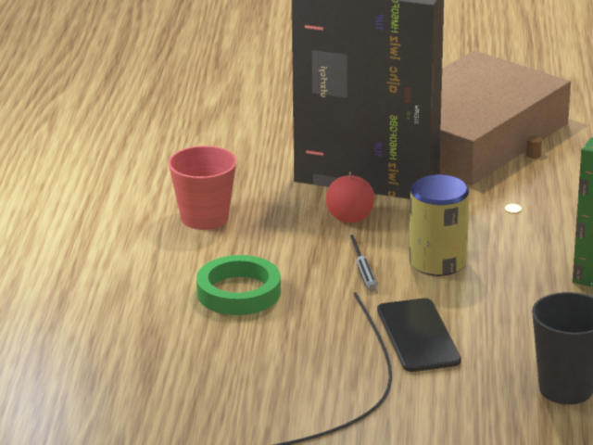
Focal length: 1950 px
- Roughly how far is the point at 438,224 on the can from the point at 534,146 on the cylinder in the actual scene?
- 0.36m
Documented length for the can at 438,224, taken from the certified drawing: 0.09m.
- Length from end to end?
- 0.09m
